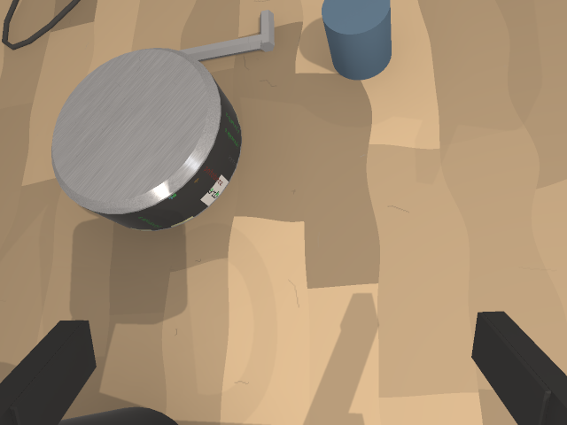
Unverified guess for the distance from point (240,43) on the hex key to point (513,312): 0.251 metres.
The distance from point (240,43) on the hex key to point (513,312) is 0.183 metres.
